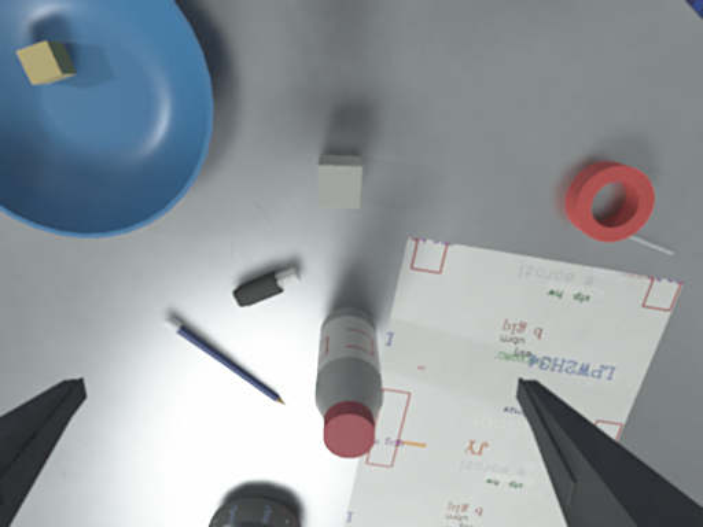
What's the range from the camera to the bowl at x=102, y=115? 0.356 metres
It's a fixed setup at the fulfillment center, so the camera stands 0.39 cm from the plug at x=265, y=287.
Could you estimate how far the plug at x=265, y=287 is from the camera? 0.39 cm can't be right. It looks like about 0.391 metres.
